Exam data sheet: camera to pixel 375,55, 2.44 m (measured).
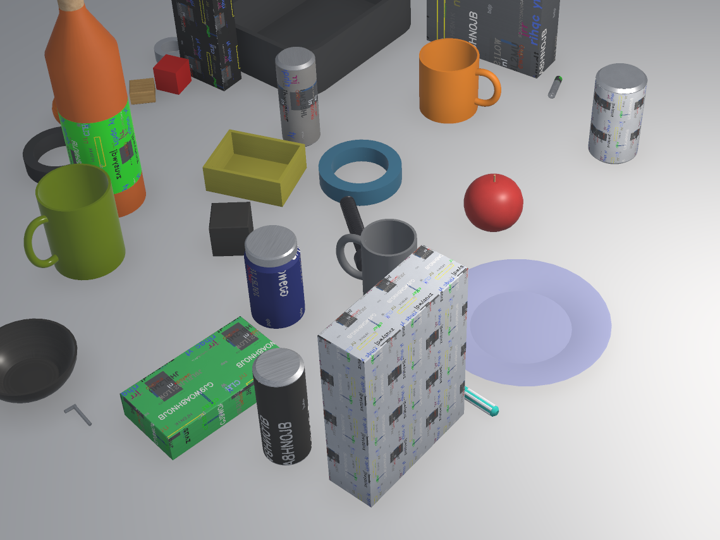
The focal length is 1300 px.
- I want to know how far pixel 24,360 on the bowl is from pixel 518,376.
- 0.71 m
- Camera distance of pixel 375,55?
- 2.44 m
